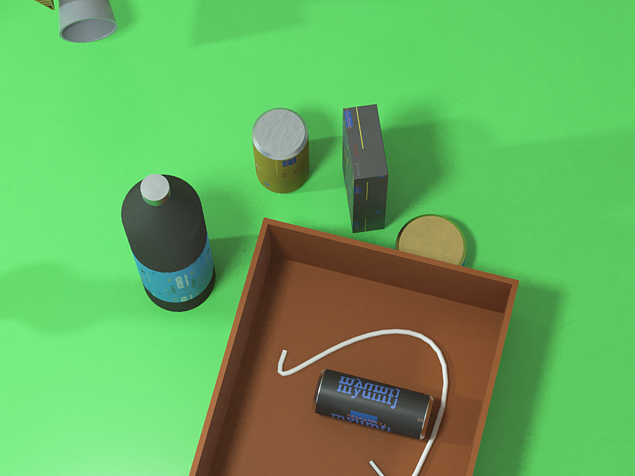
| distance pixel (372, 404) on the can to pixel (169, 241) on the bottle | 32 cm |
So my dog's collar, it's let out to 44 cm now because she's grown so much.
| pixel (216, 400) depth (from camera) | 201 cm |
